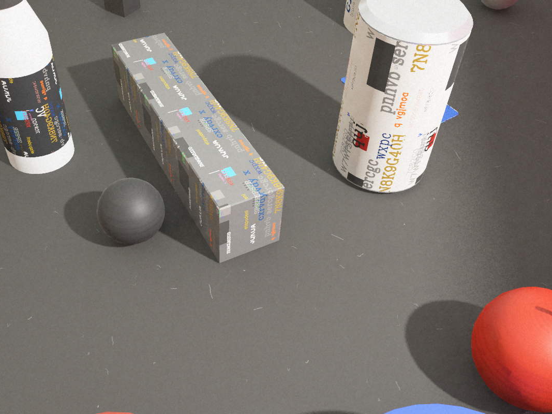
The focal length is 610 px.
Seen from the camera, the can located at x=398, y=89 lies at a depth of 35.1 cm.
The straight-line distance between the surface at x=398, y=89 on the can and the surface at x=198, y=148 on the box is 12.2 cm.
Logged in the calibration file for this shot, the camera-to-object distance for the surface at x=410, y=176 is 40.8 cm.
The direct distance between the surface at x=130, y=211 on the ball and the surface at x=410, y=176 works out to 18.6 cm.
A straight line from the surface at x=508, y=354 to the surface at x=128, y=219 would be 21.2 cm long.
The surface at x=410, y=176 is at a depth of 40.8 cm.
